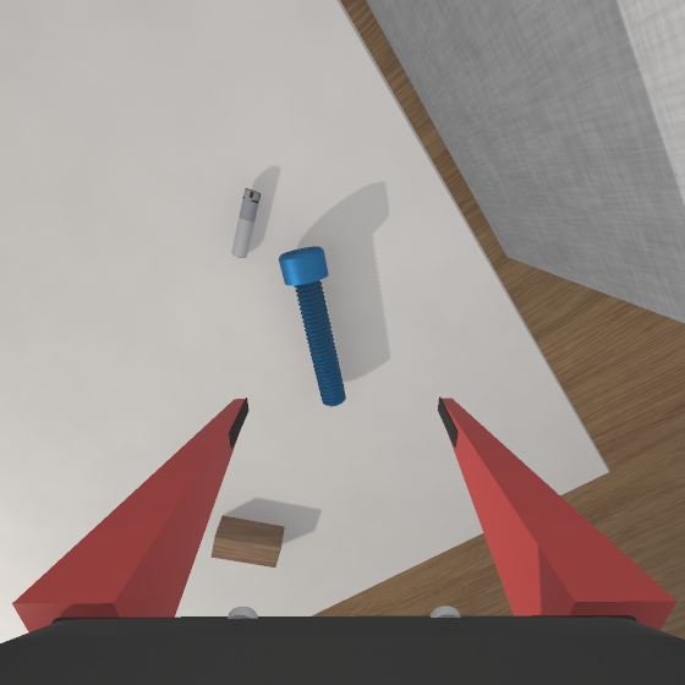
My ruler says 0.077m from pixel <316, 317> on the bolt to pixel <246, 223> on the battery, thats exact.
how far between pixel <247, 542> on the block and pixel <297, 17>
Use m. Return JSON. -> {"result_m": 0.401}
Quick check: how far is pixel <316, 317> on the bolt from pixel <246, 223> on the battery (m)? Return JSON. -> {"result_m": 0.077}
